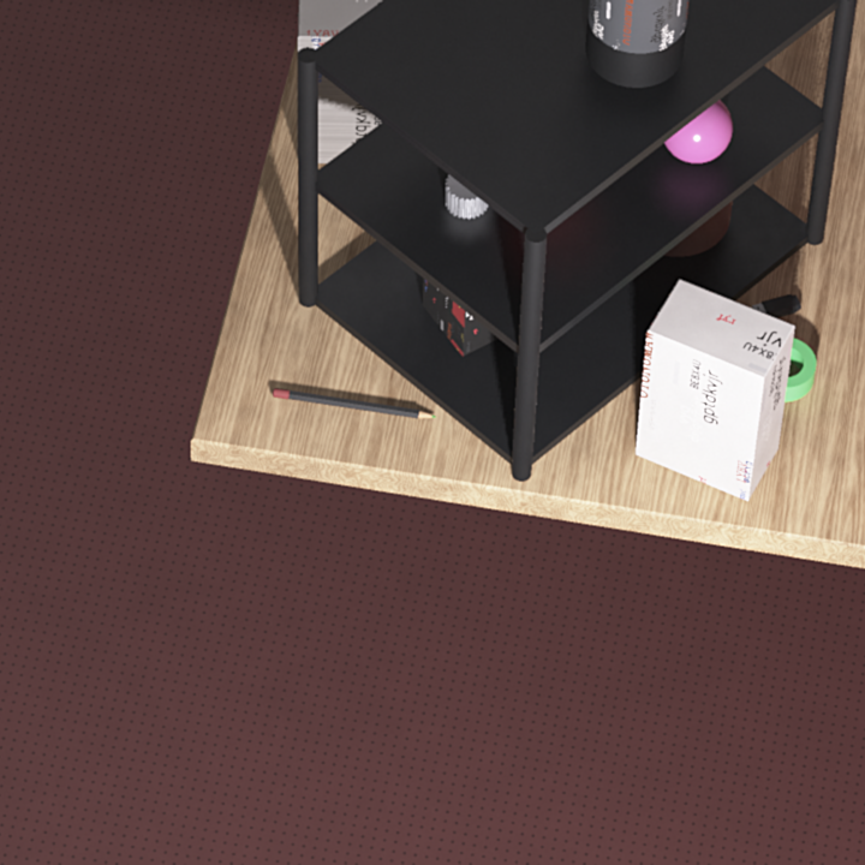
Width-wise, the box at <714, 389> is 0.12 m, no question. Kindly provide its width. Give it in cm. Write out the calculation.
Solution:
Real span ≈ 12.0 cm, as given
Answer: 12.0 cm
